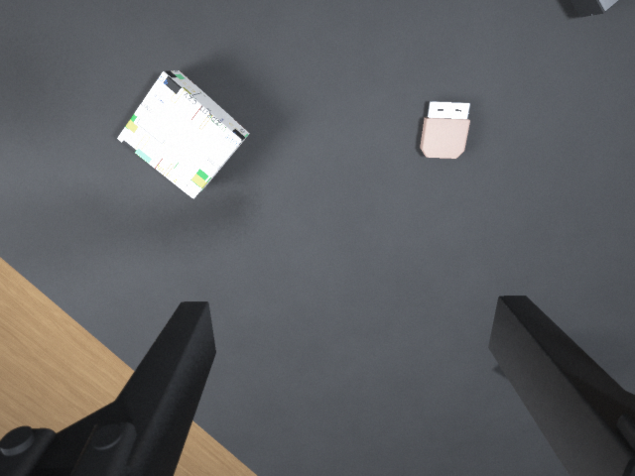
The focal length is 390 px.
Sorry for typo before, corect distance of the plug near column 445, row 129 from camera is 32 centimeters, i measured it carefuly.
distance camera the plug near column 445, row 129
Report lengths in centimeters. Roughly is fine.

32 centimeters

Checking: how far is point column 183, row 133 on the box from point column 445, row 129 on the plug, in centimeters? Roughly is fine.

~21 centimeters

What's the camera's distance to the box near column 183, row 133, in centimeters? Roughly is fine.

~30 centimeters

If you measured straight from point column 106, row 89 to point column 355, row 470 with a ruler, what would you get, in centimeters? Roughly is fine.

~53 centimeters

